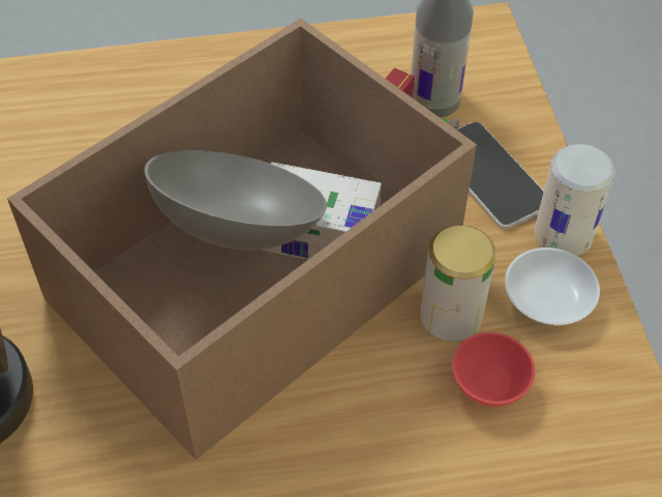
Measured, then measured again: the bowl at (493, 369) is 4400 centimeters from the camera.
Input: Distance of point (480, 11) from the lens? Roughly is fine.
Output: 143 centimeters
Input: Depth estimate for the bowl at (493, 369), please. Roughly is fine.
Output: It looks closer to 109 centimeters, so I'd double-check that 4400 centimeters.
